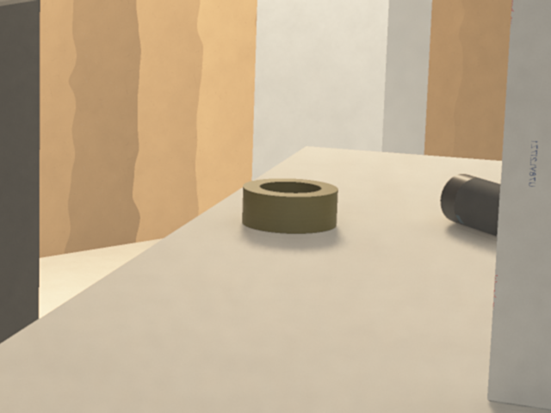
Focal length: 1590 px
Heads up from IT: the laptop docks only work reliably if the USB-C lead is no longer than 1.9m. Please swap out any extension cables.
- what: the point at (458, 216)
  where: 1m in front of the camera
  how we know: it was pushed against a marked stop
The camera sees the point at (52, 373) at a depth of 0.688m.
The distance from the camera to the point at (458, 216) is 1m.
